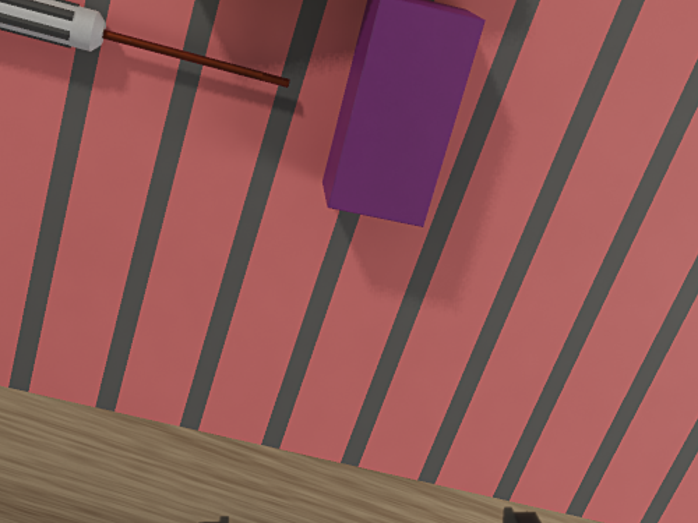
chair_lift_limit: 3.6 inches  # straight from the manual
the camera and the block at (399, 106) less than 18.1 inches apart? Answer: Yep
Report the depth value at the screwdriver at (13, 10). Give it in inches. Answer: 11.4
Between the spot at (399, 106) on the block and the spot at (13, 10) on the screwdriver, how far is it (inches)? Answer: 5.3
